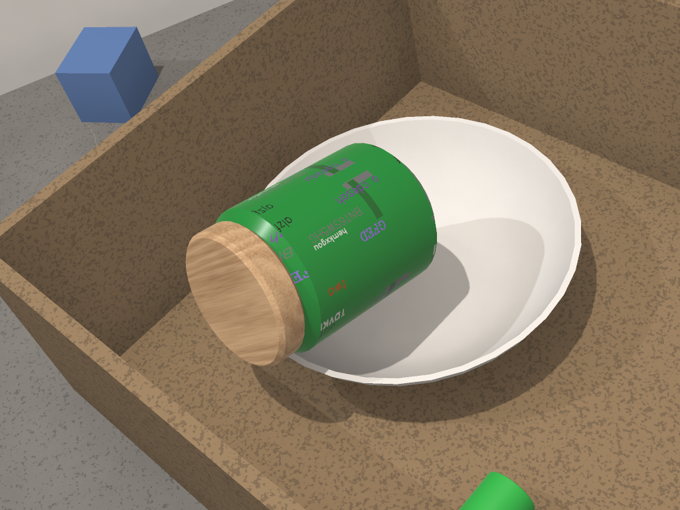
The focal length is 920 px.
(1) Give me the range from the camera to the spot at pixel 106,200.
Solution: 45.4 centimeters
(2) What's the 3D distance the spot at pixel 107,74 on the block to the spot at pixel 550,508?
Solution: 39.5 centimeters
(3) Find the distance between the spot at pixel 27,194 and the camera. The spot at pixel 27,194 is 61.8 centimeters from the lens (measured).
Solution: 61.8 centimeters
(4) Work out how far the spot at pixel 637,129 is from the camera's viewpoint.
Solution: 49.9 centimeters
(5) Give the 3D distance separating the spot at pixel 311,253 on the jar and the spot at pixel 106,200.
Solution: 12.3 centimeters
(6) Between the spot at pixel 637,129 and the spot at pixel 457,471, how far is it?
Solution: 21.1 centimeters
